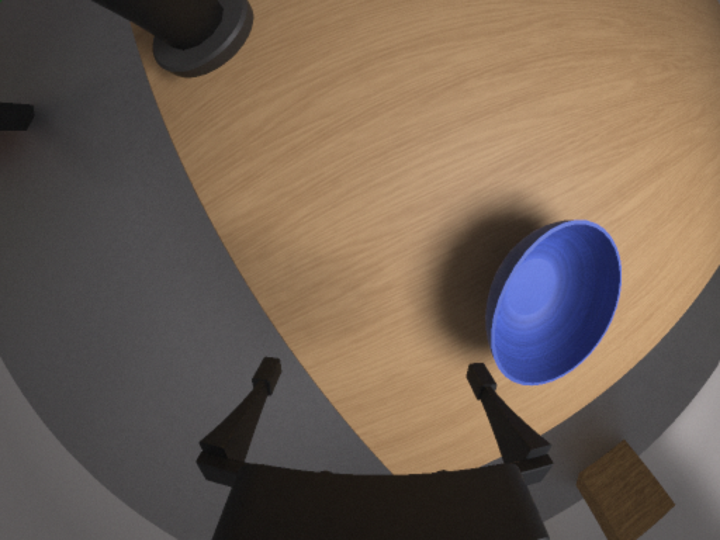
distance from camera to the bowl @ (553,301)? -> 23.1 centimetres.
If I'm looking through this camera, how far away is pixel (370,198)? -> 20.5 centimetres.
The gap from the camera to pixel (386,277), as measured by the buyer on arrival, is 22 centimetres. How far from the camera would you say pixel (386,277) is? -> 22 centimetres.
